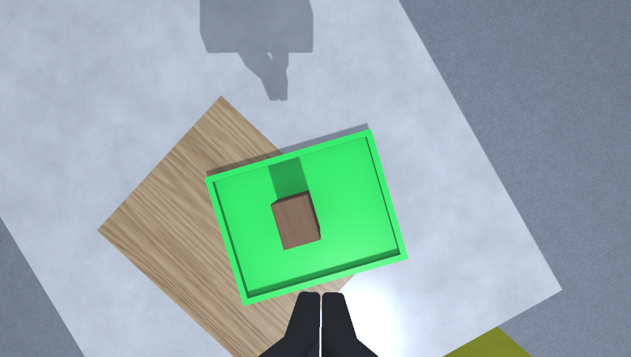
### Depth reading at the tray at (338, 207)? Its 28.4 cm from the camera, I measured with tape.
28.4 cm

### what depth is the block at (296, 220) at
23.4 cm

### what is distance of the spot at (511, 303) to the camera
28.8 cm

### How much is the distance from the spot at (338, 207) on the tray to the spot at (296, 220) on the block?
6.4 cm

